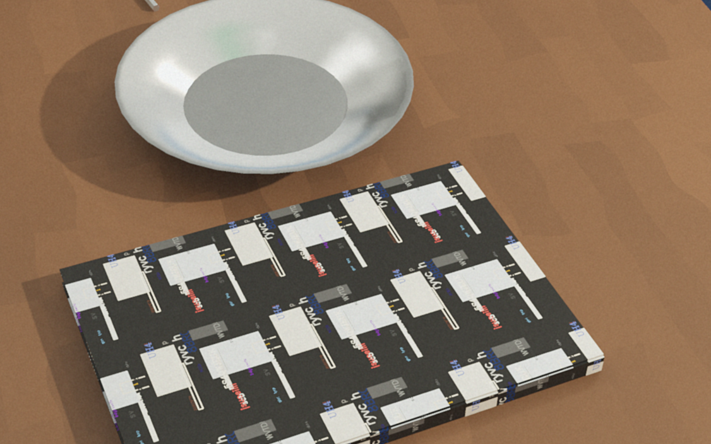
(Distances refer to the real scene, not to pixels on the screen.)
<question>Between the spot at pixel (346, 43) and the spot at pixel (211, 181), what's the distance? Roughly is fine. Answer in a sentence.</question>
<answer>As the crow flies, the spot at pixel (346, 43) to the spot at pixel (211, 181) is 0.12 m.</answer>
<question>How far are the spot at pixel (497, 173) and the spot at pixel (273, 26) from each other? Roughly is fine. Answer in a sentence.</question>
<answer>The segment joining the spot at pixel (497, 173) and the spot at pixel (273, 26) has a length of 0.16 m.</answer>
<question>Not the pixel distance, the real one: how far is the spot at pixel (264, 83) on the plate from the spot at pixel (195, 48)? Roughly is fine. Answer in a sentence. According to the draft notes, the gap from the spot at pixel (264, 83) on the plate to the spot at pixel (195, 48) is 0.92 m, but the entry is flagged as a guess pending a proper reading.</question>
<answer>A straight line from the spot at pixel (264, 83) on the plate to the spot at pixel (195, 48) would be 0.05 m long.</answer>
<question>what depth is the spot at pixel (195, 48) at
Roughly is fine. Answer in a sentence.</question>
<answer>The range from the camera to the spot at pixel (195, 48) is 0.72 m.</answer>
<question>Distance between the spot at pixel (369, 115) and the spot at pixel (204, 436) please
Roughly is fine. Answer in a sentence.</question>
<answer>Measured point to point, the spot at pixel (369, 115) and the spot at pixel (204, 436) are 0.22 m apart.</answer>
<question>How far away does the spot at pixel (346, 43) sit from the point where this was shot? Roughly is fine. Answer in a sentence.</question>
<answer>The distance from the camera to the spot at pixel (346, 43) is 0.72 m.</answer>
